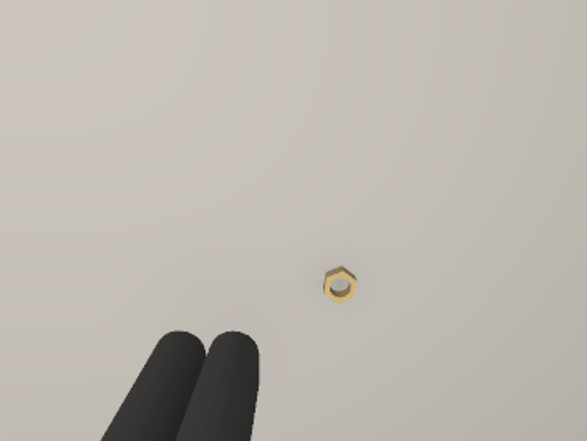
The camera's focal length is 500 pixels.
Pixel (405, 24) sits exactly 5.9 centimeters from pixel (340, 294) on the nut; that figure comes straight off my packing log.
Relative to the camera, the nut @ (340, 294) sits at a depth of 11.9 centimeters.
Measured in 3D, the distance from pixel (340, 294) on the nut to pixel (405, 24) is 5.9 centimeters.
